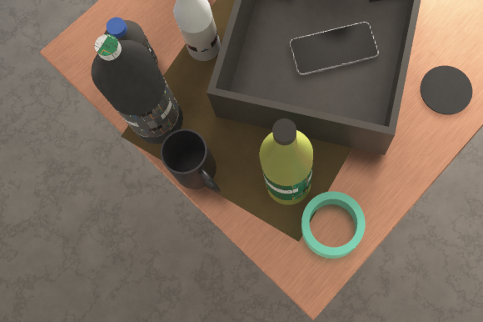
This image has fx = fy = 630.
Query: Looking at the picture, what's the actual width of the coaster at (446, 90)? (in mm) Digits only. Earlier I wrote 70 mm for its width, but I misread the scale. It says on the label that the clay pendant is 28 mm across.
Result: 90
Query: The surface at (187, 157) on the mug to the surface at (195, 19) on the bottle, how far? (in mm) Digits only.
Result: 238
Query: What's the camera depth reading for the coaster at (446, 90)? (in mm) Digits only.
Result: 1109
